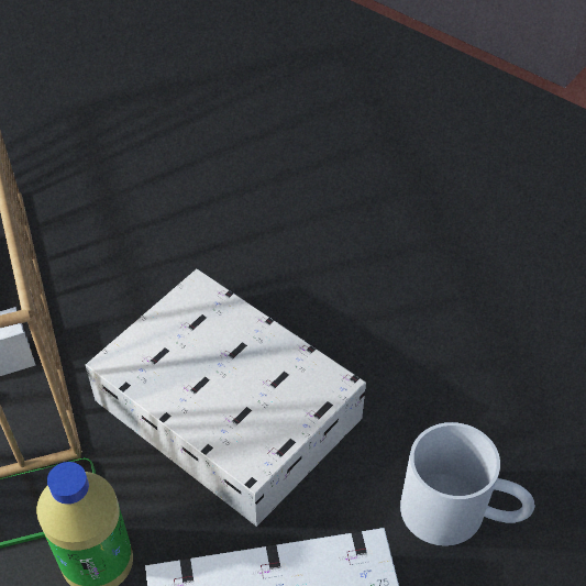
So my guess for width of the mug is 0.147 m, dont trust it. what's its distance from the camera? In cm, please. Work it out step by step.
True size ≈ 9.0 cm
Edge pixels: (401, 501), (499, 465)
Apparent size = √((499 − 401)² + (501 − 465)²) = 104 px
Focal length ≈ 1030 px
Distance from the camera = focal length × true size ÷ apparent size = 1030 × 9.0 ÷ 104 = 89.1 cm
